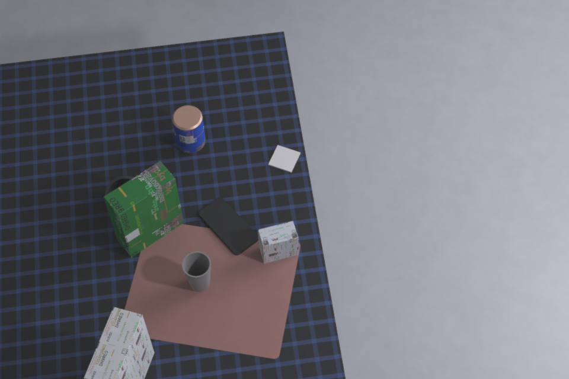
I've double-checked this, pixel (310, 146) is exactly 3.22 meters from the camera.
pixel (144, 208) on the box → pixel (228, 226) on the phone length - 0.23 meters
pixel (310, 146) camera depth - 3.22 meters
